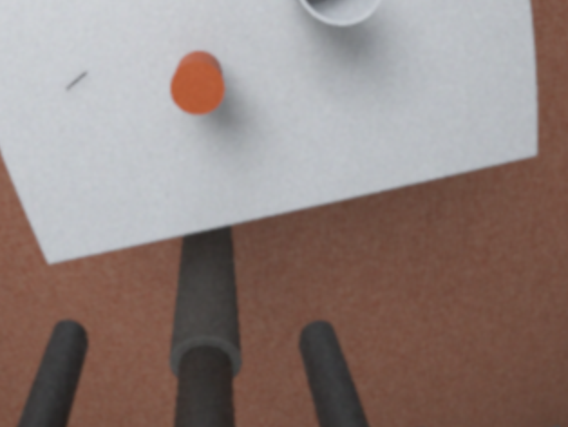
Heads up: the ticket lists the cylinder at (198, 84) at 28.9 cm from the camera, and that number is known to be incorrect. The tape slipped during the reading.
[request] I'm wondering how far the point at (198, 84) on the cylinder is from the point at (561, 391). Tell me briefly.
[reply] Roughly 204.5 cm.
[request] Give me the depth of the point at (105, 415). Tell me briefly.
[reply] I'd say 145.9 cm.
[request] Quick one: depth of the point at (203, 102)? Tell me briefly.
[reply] Somewhere near 37.4 cm.
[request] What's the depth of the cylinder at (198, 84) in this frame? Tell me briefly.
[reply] Somewhere near 36.7 cm.
